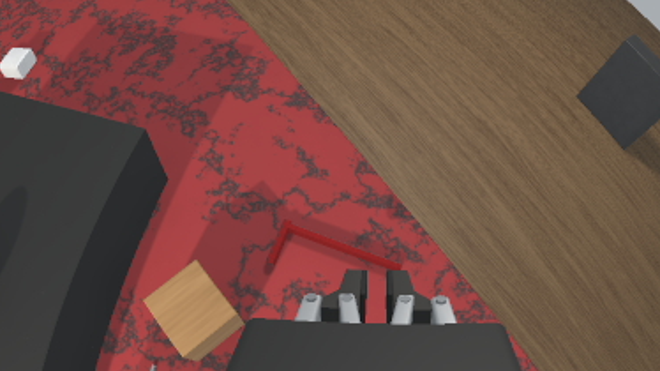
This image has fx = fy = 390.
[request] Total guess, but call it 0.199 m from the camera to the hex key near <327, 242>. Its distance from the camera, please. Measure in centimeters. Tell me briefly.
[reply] 24.7 centimetres or so.
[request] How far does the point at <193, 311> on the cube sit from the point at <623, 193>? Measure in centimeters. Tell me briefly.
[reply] 204.2 centimetres
